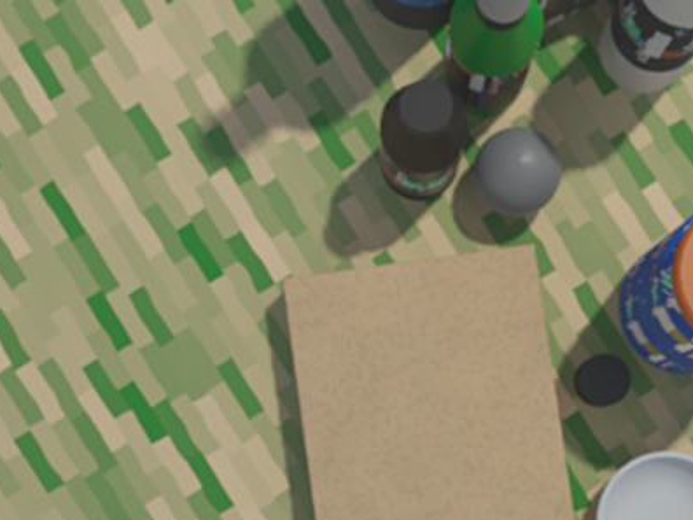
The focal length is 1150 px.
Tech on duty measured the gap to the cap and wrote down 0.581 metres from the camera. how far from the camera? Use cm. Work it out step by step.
Distance from the camera = 58.1 cm (from the question)
No estimate is needed, so the answer is 58.1 cm.
